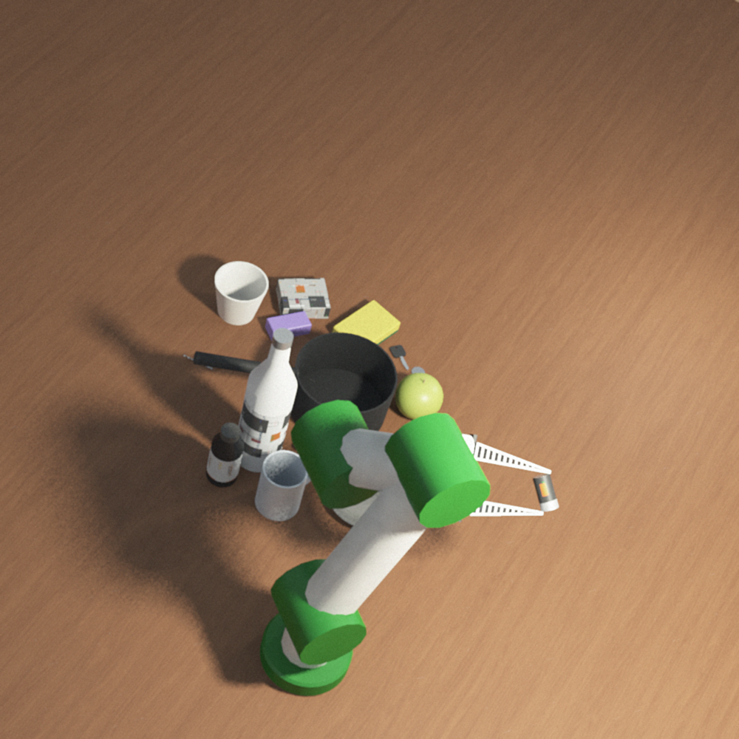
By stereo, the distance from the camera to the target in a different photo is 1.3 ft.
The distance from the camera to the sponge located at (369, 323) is 9.6 ft.
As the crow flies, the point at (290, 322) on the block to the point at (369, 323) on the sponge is 0.5 ft.
